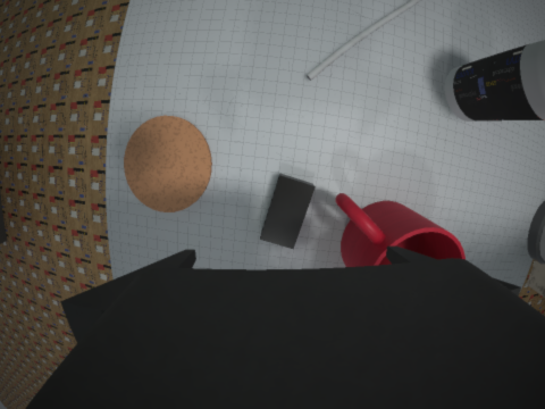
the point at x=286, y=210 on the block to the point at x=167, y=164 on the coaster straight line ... 11.2 cm
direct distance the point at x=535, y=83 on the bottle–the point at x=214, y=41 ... 24.7 cm
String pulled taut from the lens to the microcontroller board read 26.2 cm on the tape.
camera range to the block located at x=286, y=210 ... 21.9 cm
